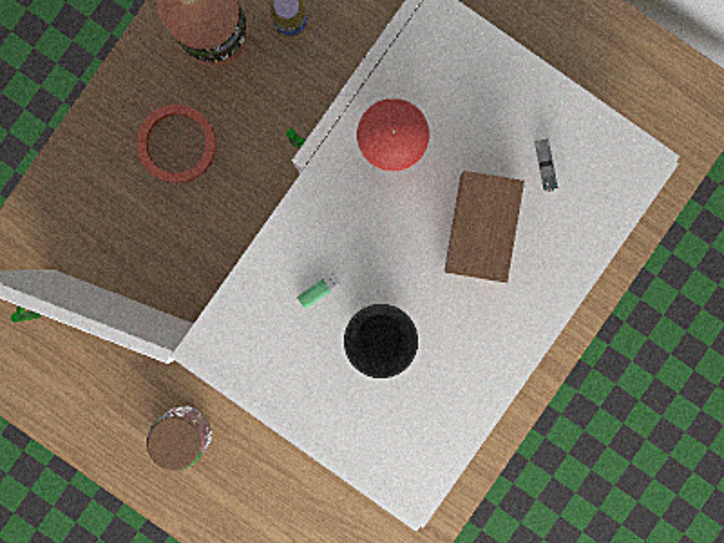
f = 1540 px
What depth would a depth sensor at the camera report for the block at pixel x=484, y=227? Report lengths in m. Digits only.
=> 1.46
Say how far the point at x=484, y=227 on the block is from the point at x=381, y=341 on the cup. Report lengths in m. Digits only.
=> 0.16
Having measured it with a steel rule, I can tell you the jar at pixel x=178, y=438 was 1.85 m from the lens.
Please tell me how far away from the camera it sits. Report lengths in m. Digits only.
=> 1.85
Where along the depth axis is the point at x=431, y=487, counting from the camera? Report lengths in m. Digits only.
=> 1.52
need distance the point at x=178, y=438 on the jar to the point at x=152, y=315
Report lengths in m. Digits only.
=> 0.15
